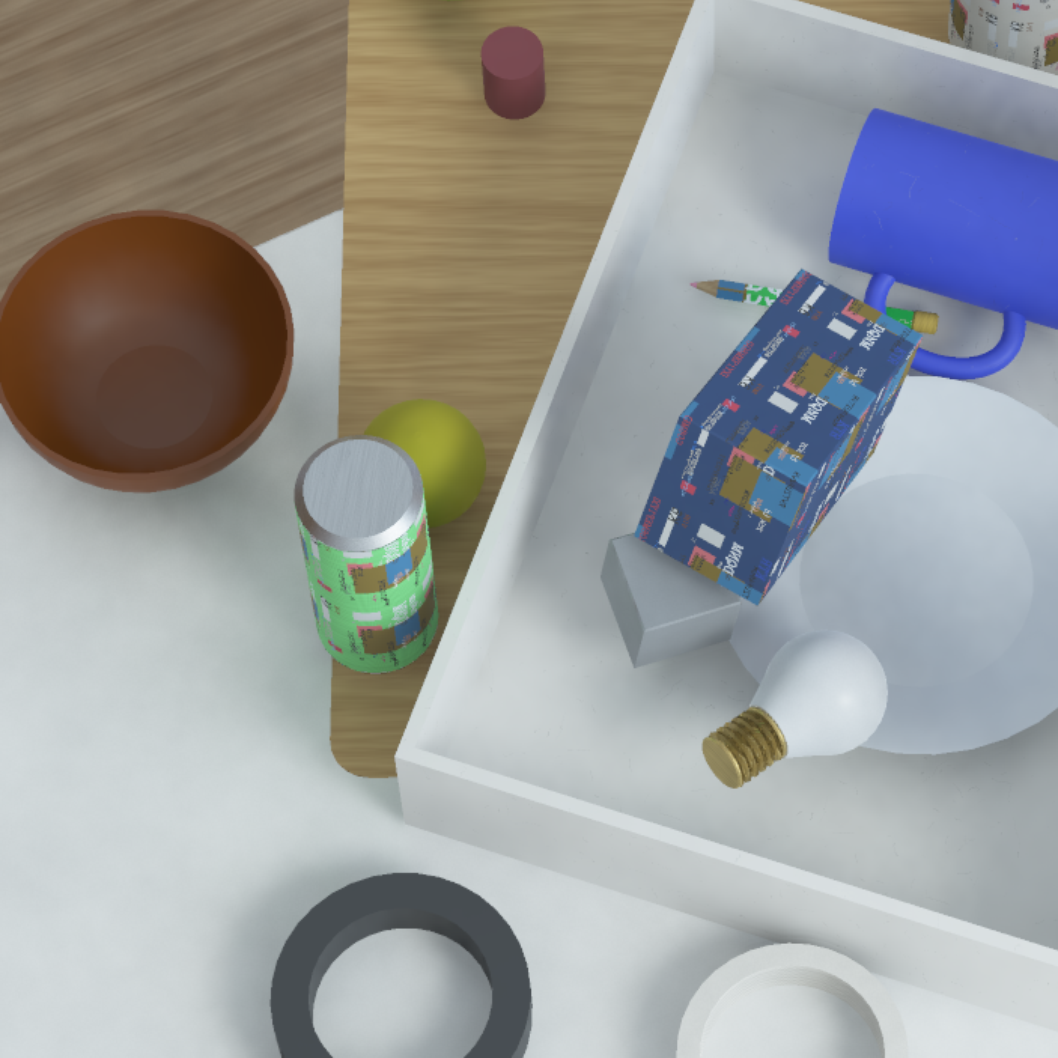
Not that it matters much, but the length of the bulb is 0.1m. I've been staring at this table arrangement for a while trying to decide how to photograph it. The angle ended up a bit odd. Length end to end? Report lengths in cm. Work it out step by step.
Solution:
Physical size ~ 10.0 cm (from the question)
Answer: 10.0 cm
